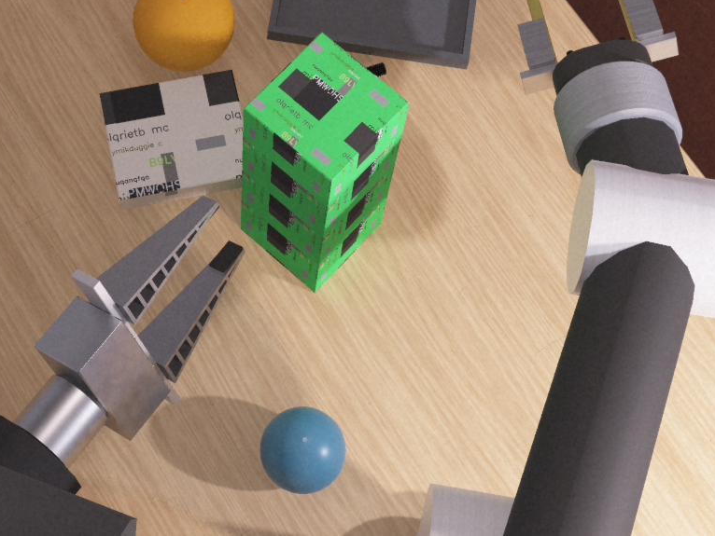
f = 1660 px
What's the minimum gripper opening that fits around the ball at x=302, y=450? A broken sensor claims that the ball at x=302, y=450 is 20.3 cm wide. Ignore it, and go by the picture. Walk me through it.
Depth ≈ 107.6 cm
Edge pixels: (259, 450), (345, 450)
Size in pixels = 345 - 259 = 86 px
Actual size = depth · size in pixels / focal length = 107.6 · 86 / 1660 = 5.6 cm
